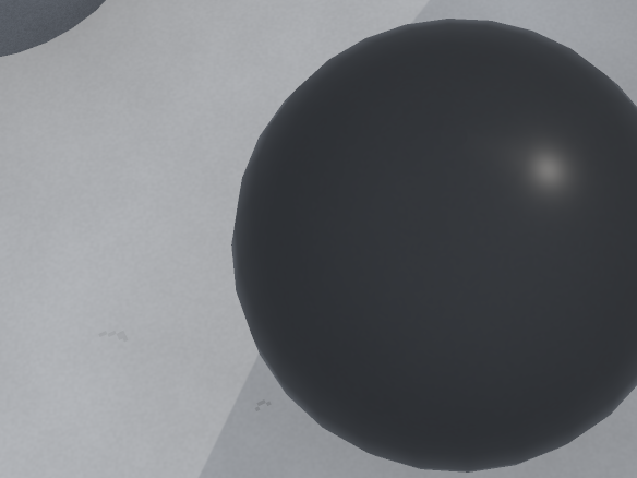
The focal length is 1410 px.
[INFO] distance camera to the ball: 177 mm
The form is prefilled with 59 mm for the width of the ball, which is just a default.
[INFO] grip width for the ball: 63 mm
